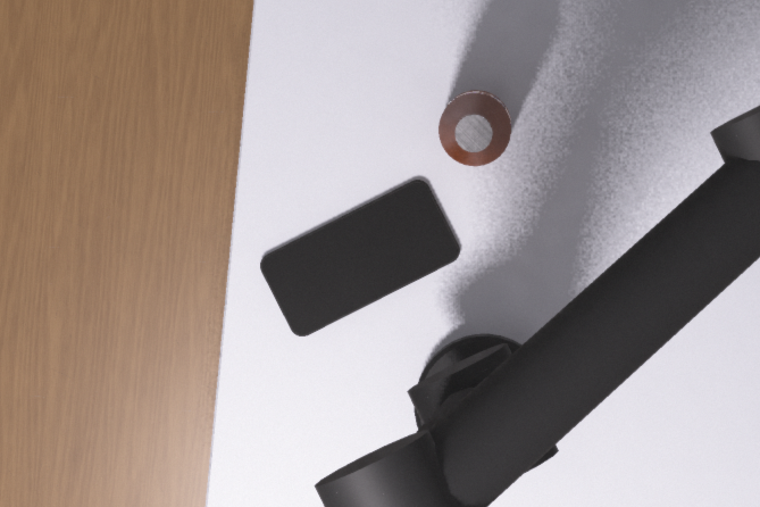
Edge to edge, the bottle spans 0.06m.
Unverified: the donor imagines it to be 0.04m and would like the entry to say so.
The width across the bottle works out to 0.06m.
